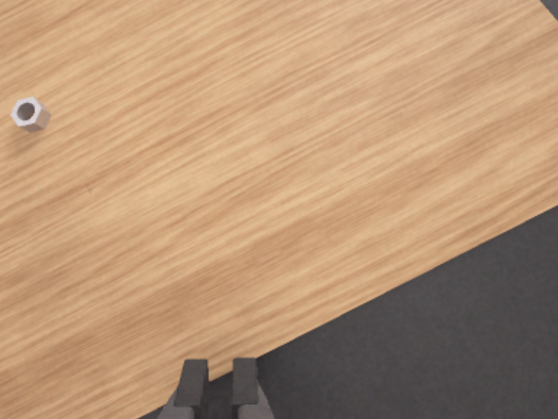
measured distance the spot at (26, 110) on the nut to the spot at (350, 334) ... 167 mm
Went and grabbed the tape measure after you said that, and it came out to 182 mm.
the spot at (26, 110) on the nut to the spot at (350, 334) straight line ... 182 mm
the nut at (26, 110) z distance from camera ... 150 mm
